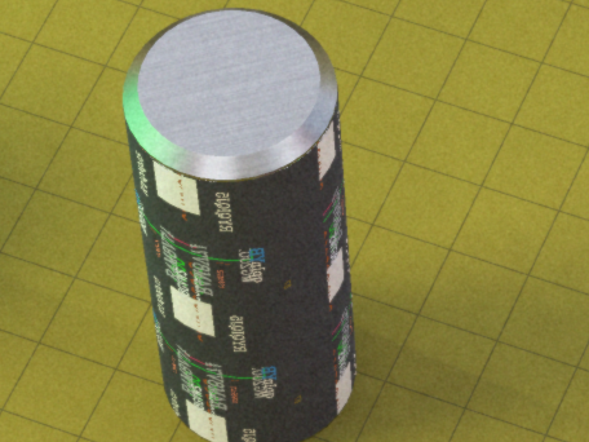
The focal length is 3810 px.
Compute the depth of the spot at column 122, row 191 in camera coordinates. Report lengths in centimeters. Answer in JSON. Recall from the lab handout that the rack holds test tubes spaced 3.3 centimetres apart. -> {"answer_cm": 108.5}
